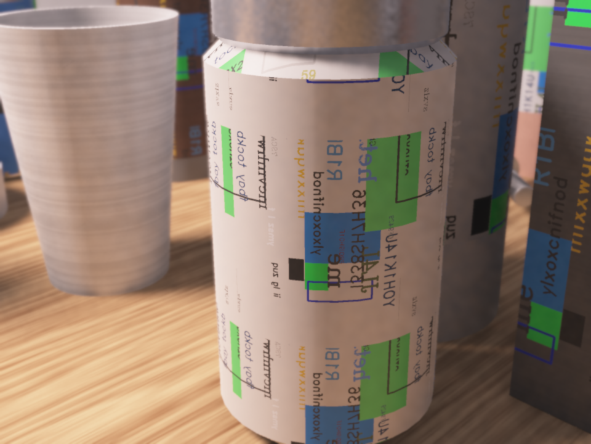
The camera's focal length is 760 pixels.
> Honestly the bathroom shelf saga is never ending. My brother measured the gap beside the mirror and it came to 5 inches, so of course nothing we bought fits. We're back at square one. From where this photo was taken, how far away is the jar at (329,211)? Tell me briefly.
The jar at (329,211) sits about 8 inches away.
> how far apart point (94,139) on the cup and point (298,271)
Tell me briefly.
It's about 5 inches.
